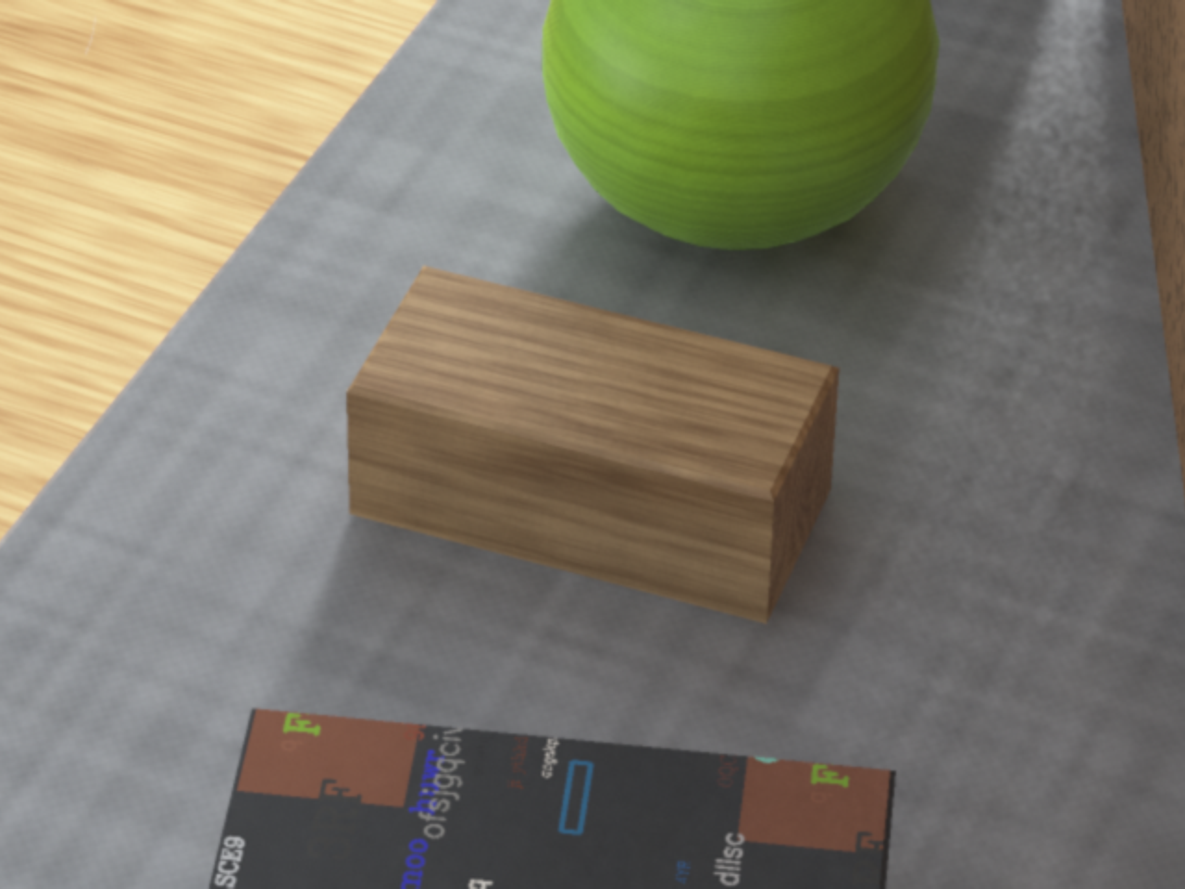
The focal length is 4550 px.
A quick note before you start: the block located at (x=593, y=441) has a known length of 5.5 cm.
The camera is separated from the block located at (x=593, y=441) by 49.5 cm.
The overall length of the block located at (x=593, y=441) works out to 5.5 cm.
